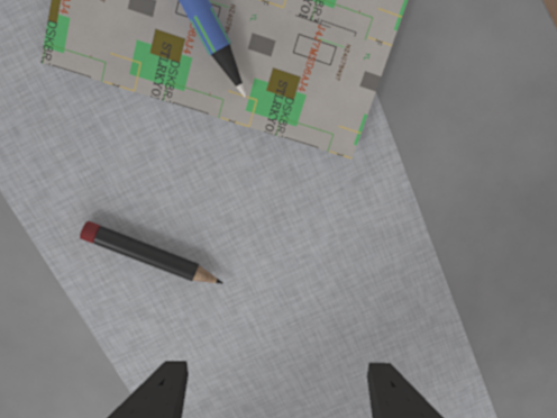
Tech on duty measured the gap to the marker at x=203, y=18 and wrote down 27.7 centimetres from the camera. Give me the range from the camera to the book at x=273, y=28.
Around 29.4 centimetres
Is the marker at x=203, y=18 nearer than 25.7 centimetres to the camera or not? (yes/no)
No
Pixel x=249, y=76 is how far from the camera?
Around 30 centimetres
